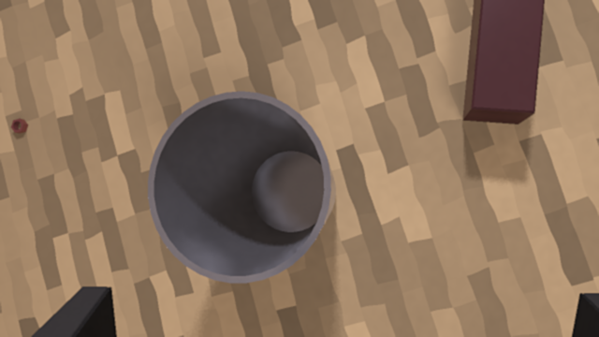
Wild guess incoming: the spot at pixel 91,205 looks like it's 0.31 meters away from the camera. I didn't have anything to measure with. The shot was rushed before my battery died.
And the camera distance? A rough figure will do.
~0.36 meters
